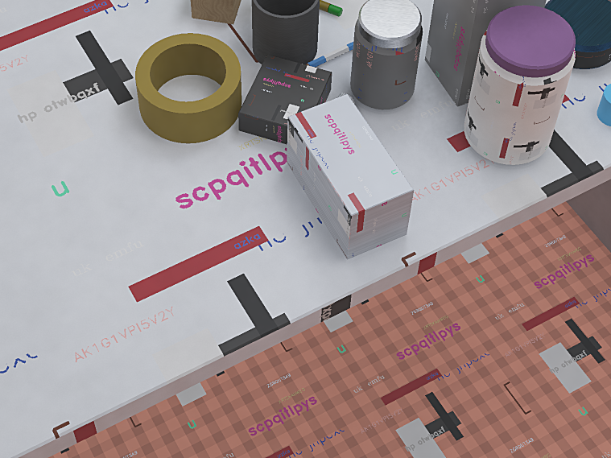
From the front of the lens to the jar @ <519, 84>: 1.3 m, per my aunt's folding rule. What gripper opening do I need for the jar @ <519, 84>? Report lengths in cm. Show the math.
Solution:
Depth ≈ 130.0 cm (from the question)
Edge pixels: (474, 75), (564, 94)
Apparent size = √((564 − 474)² + (94 − 75)²) = 92 px
Focal length ≈ 1190 px
Real size = depth × apparent size / focal length = 130.0 × 92 / 1190 = 10.1 cm
